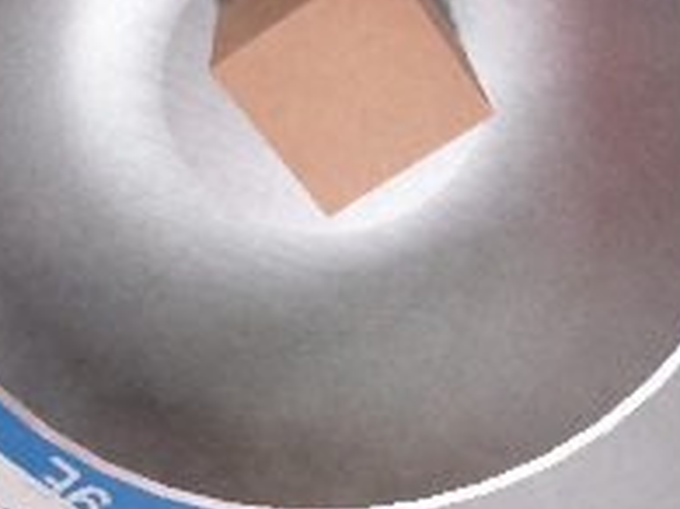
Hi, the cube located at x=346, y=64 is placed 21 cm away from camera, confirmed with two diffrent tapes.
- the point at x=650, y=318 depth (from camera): 25 cm
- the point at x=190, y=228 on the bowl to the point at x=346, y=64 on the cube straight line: 8 cm
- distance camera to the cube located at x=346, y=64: 21 cm
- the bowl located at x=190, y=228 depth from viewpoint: 27 cm
